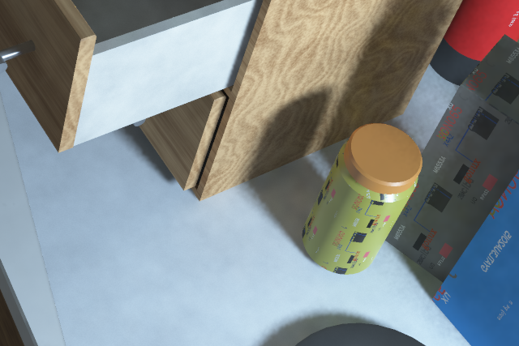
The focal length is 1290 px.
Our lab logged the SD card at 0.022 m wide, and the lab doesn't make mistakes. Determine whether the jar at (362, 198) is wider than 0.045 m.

Yes

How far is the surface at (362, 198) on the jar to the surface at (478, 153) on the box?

It's about 0.095 m.

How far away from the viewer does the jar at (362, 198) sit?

Roughly 0.99 m from the viewpoint.

